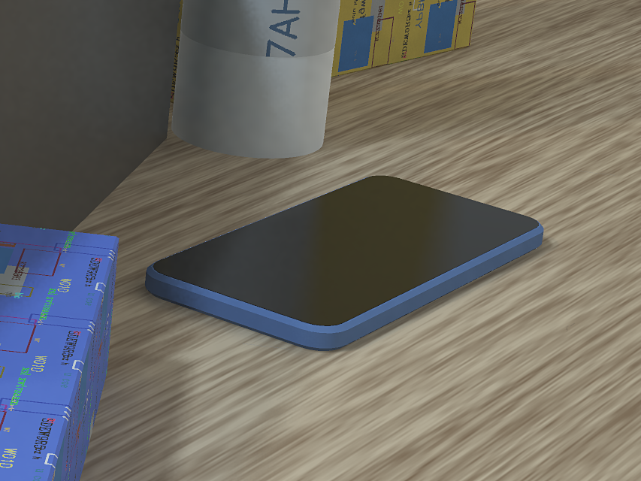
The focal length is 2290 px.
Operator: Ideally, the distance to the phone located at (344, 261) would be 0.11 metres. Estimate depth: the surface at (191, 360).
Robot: 0.678 metres
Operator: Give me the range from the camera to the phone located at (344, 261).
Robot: 0.749 metres
